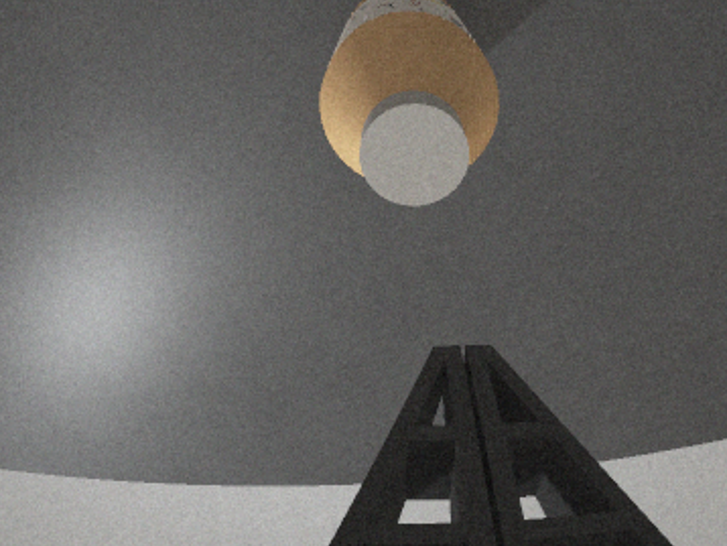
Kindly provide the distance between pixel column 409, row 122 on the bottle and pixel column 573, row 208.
0.208 meters
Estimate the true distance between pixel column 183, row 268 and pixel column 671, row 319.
0.32 meters
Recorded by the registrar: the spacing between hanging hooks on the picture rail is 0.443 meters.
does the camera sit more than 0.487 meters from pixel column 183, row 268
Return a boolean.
False
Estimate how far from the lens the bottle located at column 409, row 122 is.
0.158 meters
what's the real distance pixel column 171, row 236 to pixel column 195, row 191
0.036 meters
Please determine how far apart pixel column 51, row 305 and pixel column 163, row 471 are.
0.176 meters
